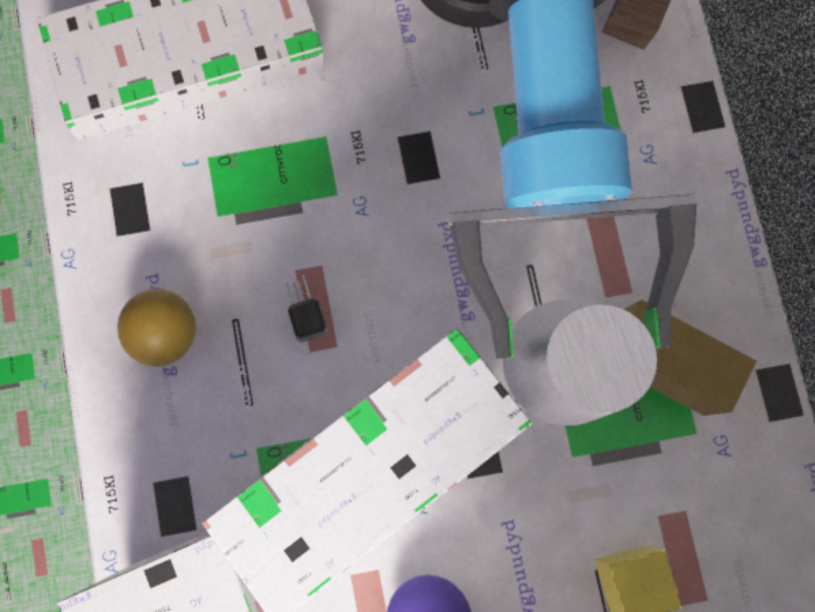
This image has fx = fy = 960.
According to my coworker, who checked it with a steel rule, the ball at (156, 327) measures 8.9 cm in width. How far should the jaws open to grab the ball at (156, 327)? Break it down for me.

Real size = 8.9 cm (your figure)
Answer: 8.9 cm
